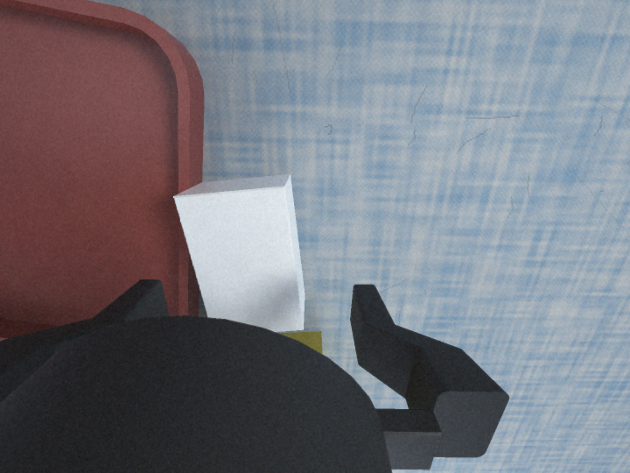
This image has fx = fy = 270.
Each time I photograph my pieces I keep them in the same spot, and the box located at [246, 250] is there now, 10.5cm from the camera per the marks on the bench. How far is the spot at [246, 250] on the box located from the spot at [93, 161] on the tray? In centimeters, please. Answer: 8cm.
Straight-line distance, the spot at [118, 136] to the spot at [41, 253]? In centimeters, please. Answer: 7.4cm.
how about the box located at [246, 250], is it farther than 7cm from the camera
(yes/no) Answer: Yes.
